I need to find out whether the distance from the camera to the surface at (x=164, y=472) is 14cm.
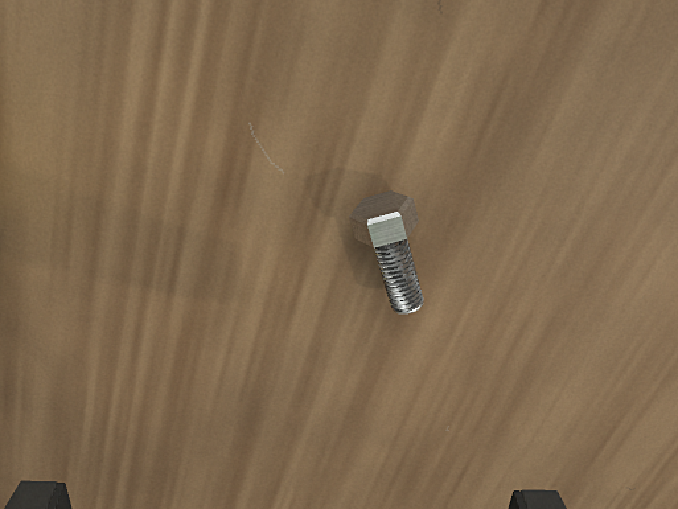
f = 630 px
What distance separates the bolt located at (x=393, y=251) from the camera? About 17.1cm from the camera.
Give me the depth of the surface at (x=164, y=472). I'd say 22.5cm.
